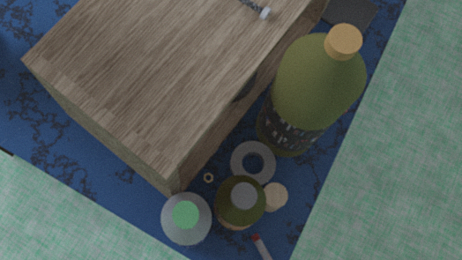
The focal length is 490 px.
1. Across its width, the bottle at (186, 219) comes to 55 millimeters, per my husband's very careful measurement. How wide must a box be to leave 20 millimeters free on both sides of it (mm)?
95 millimeters
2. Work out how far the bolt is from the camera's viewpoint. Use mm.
approx. 485 millimeters
